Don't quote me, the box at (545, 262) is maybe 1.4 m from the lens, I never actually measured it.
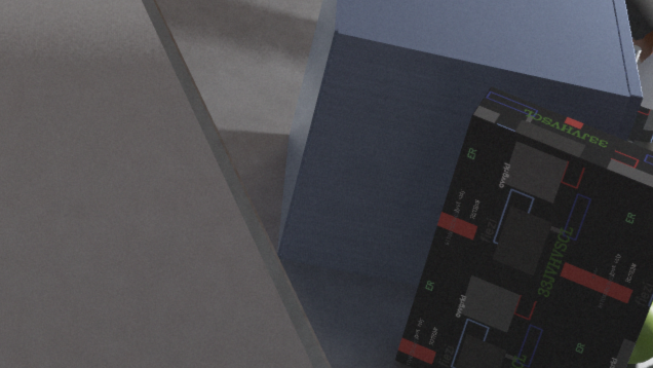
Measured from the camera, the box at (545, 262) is 1.74 m away.
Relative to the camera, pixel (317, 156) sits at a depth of 1.88 m.
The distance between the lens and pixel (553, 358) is 1.79 m.
